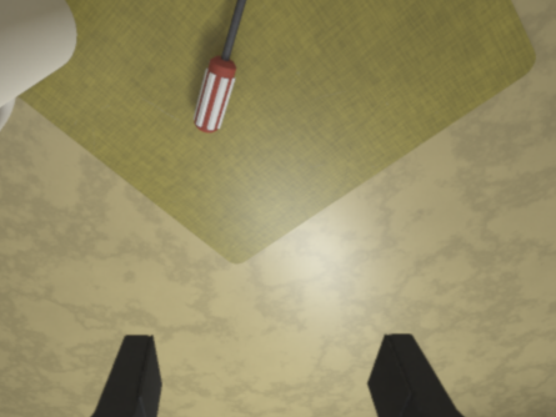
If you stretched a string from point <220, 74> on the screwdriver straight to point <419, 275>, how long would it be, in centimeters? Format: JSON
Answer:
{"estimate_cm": 30.7}
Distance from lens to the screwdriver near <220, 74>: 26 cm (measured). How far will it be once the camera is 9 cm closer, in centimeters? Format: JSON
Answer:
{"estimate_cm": 17}
